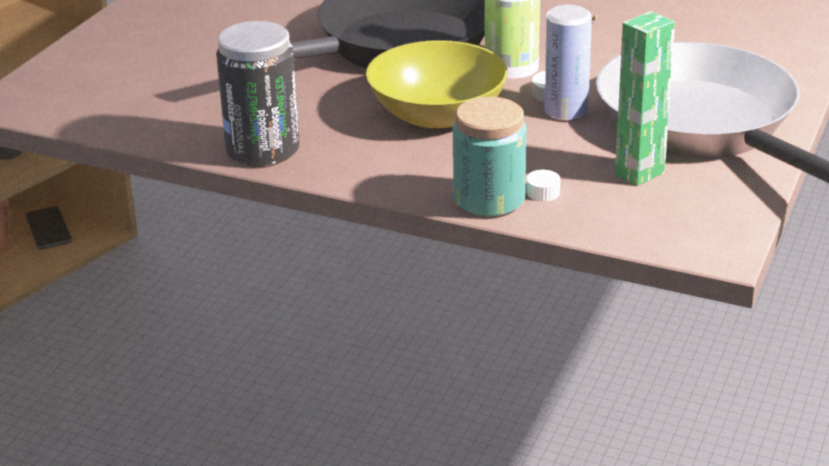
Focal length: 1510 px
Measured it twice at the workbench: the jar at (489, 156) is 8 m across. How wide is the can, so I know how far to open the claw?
5 cm

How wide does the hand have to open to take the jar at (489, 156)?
Roughly 8 cm. The 8 m figure must have the wrong number or unit.

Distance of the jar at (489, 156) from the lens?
160 cm

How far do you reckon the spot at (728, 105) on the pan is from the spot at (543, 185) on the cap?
32 cm

